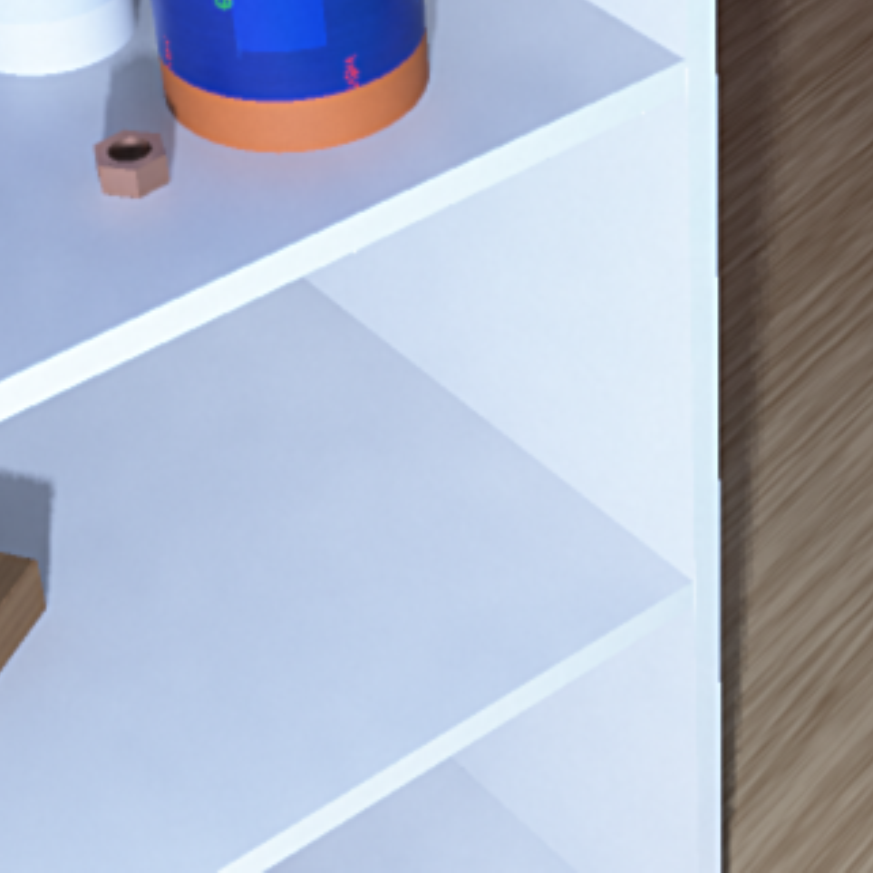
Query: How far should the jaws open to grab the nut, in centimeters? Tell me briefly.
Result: I'd estimate 1.6 cm.
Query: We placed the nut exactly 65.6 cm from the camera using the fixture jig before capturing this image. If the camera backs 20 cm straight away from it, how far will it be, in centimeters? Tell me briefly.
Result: Going by the figure you gave, it's 85.6 cm.
